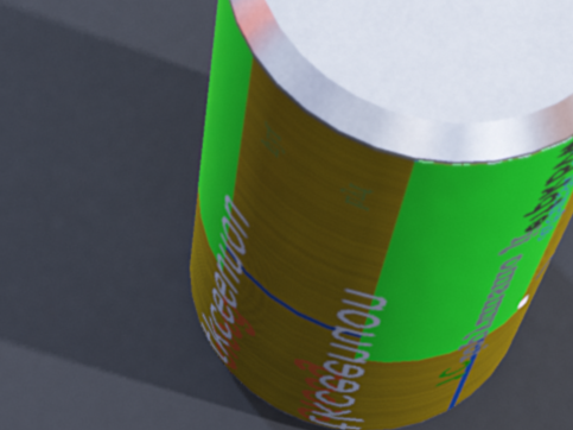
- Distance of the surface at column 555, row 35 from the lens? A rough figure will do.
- 31cm.
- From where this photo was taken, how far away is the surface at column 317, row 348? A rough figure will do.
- 37cm.
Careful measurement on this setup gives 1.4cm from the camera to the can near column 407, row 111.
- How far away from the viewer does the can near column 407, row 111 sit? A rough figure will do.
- 1.4cm can't be right. It looks like about 30cm.
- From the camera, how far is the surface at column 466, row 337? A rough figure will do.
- 37cm.
